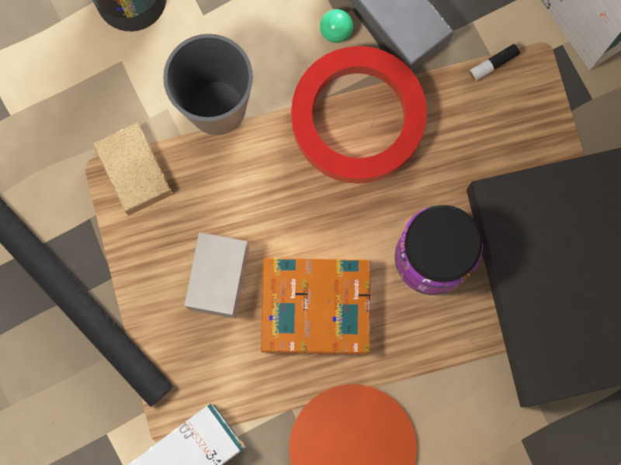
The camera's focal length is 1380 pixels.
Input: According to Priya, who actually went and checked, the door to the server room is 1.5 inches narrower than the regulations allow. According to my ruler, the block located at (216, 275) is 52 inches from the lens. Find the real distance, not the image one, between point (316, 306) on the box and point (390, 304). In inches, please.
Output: 3.2
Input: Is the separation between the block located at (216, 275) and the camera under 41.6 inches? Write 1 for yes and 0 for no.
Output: 0
